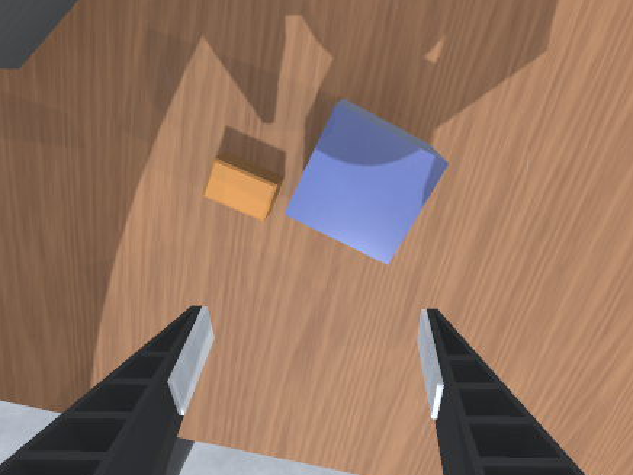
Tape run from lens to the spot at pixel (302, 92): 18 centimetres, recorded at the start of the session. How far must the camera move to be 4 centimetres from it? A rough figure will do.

Going by the figure you gave, it's 14 centimetres.

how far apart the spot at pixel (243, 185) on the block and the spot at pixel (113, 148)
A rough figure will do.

Straight line: 7 centimetres.

